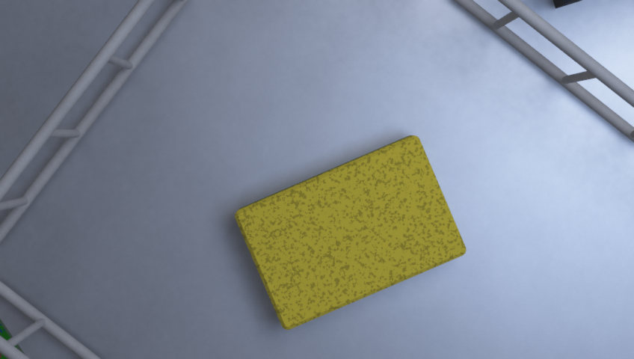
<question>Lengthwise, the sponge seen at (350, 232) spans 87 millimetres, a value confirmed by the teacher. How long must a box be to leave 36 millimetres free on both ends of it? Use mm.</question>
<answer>159 millimetres</answer>
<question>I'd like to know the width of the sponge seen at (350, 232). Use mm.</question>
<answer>57 millimetres</answer>
